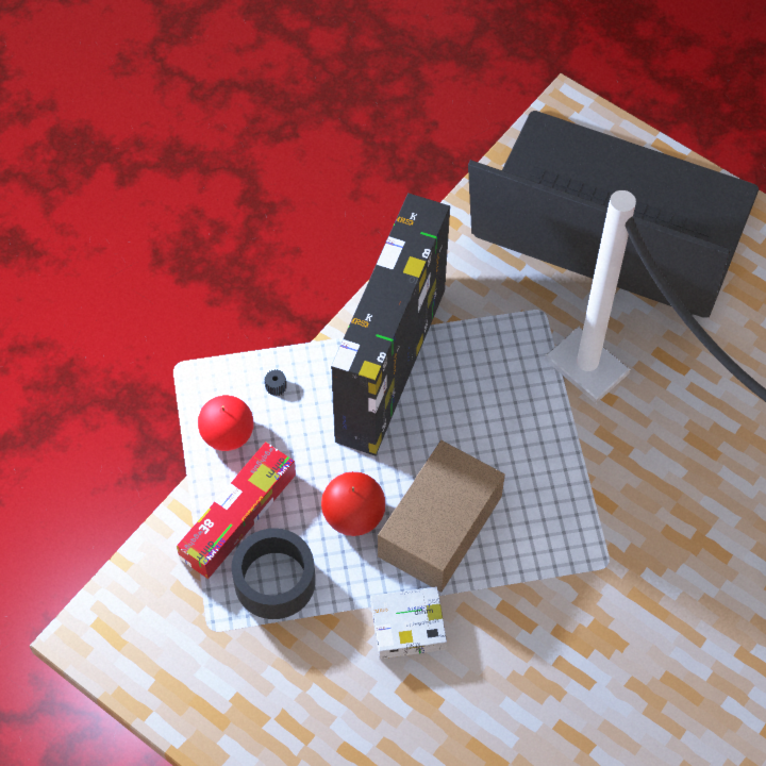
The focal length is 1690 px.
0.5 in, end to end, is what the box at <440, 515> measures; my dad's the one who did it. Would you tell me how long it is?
Roughly 0.5 feet. The 0.5 in figure must have the wrong number or unit.
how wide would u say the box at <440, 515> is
0.3 feet.
